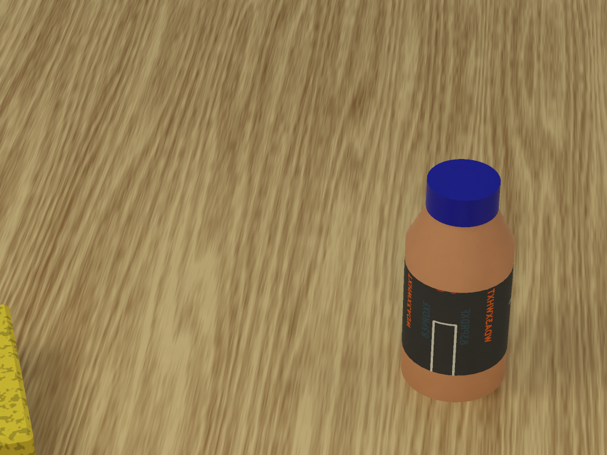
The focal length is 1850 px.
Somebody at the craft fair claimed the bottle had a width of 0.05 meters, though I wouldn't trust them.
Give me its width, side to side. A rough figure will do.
around 0.04 meters
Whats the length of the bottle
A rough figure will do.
around 0.11 meters
